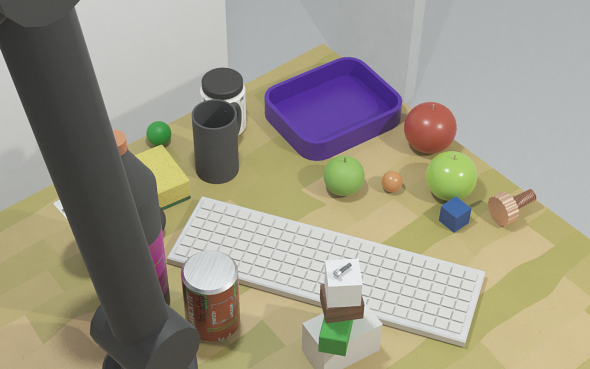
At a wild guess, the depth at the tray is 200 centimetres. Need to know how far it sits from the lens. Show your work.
Real size ≈ 20.1 cm
Edge pixels: (278, 132), (386, 82)
Apparent size = √((386 − 278)² + (132 − 82)²) = 119 px
Focal length ≈ 1050 px
Distance from the camera = focal length × real size ÷ apparent size = 1050 × 20.1 ÷ 119 = 177.4 cm
